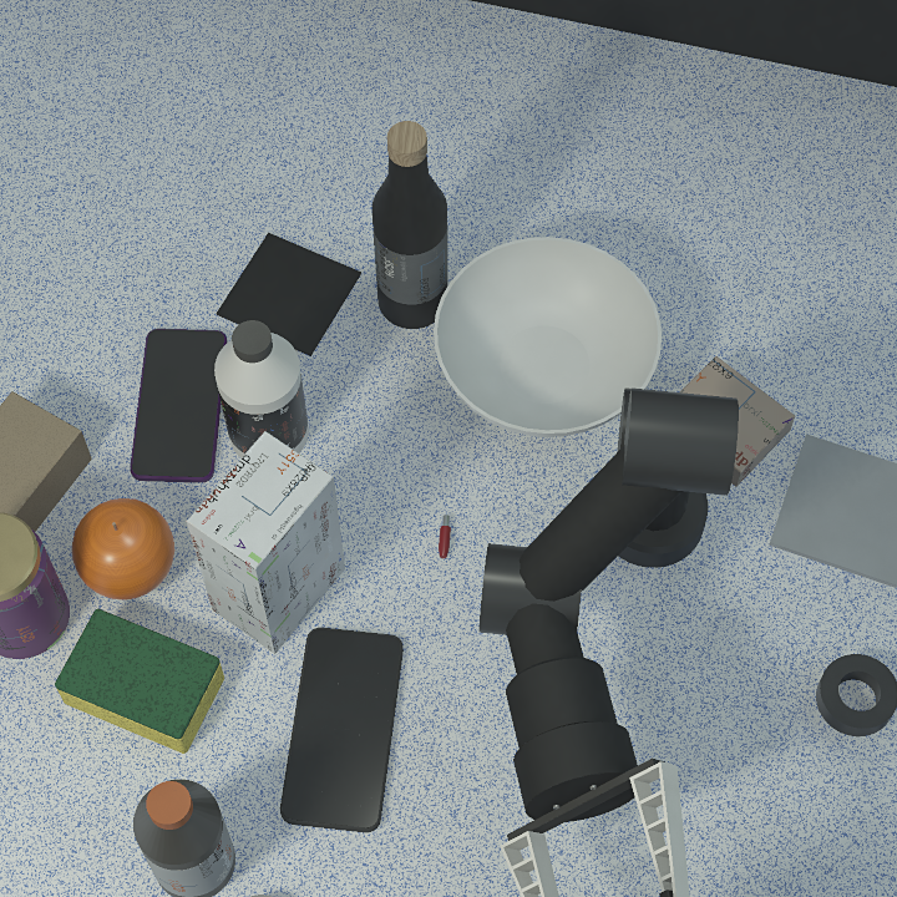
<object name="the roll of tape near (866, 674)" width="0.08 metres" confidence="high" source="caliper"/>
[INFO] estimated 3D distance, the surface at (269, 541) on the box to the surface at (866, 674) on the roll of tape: 0.63 metres.
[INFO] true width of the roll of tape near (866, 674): 0.08 metres.
